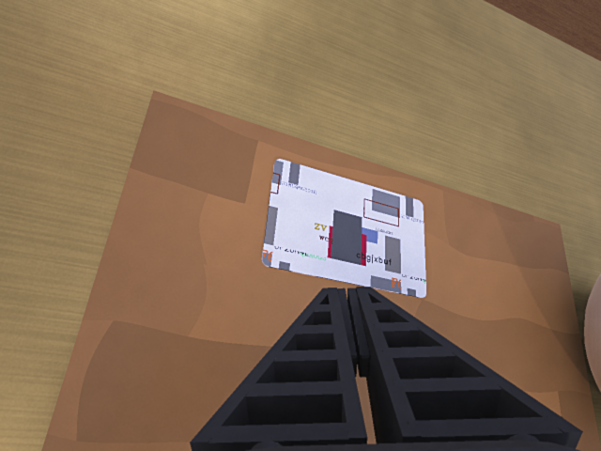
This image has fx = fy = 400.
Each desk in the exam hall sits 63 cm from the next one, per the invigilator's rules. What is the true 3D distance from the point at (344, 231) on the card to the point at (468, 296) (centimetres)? My estimate is 7.7 centimeters.
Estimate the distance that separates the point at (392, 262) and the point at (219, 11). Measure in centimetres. About 15.9 centimeters.
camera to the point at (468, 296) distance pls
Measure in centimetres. That's 20.9 centimeters.
